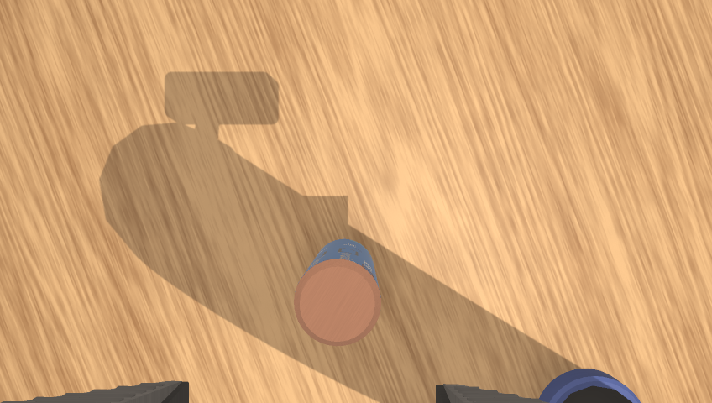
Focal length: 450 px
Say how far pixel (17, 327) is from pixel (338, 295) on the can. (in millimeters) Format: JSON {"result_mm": 330}
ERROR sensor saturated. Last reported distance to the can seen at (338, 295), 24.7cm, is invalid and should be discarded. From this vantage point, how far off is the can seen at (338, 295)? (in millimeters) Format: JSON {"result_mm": 269}
